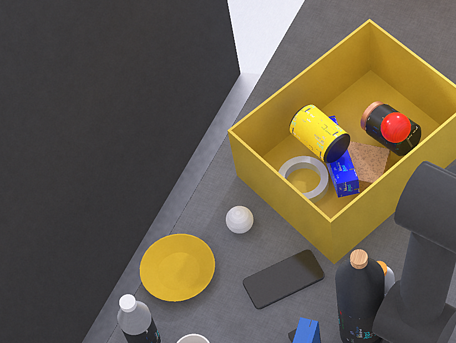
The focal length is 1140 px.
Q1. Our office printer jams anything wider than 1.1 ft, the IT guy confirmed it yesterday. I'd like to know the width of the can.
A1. Roughly 0.2 ft.

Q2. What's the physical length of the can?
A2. Roughly 0.4 ft.

